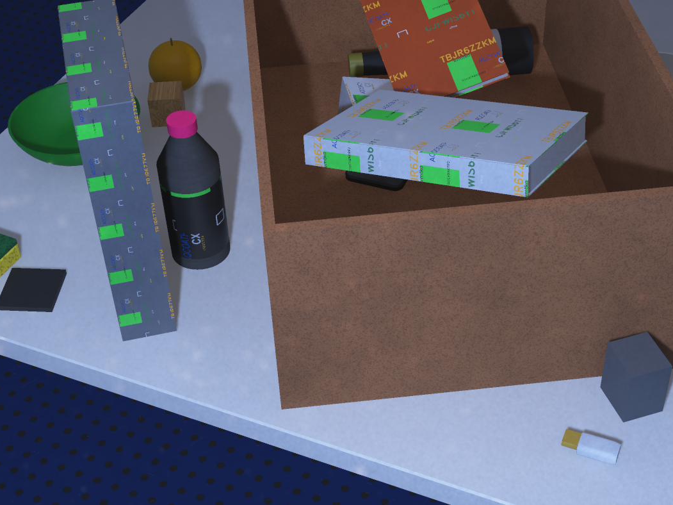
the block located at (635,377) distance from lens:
105.8 cm
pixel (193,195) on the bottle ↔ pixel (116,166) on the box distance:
15.9 cm
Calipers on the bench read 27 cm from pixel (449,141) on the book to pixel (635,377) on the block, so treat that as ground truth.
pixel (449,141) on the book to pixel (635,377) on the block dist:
27 cm
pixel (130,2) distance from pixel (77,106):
210.3 cm
